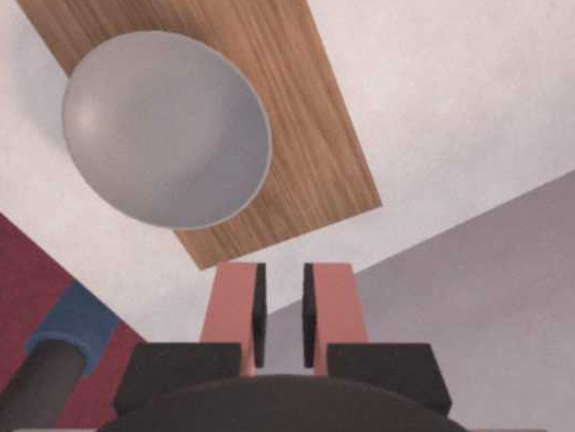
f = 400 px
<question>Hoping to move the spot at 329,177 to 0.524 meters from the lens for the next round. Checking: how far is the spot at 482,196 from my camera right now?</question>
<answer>Close to 0.417 meters.</answer>
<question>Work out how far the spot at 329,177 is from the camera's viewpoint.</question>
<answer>0.405 meters or so.</answer>
